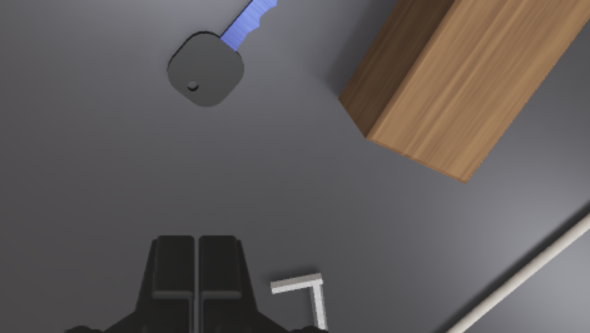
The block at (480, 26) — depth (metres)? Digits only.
0.207

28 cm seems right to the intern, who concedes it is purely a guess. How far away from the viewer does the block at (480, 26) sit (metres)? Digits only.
0.207

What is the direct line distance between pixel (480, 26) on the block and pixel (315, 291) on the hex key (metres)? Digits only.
0.135

